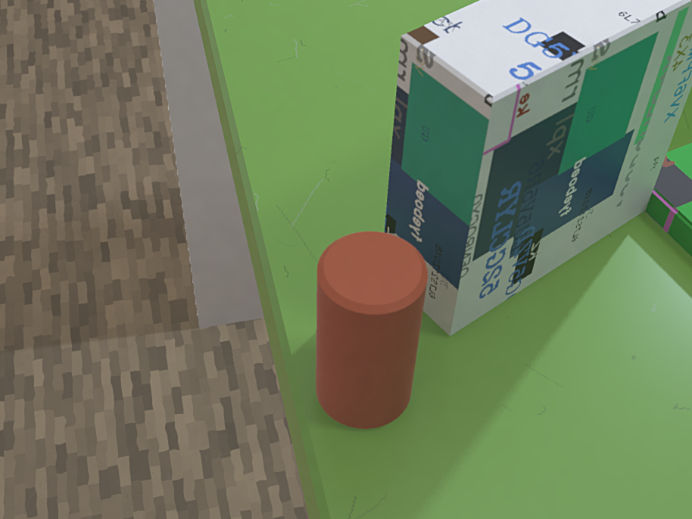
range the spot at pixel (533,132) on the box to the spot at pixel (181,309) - 38.2 inches
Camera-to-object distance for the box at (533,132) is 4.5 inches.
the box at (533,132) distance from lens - 4.5 inches
